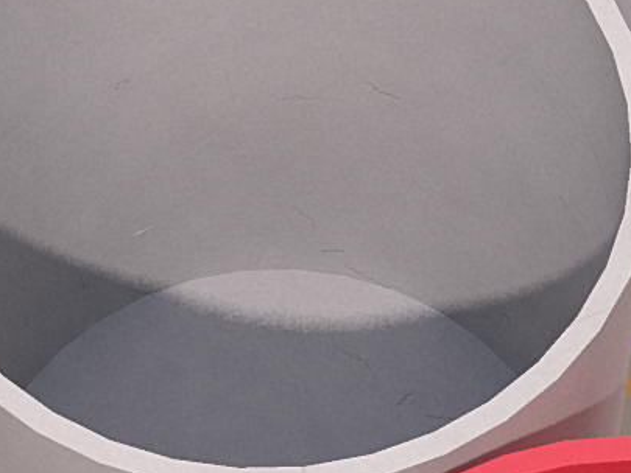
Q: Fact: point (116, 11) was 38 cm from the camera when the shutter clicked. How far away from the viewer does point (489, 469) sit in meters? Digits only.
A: 0.329
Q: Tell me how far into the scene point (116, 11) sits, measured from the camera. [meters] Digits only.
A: 0.38
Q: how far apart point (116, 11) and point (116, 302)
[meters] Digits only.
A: 0.056
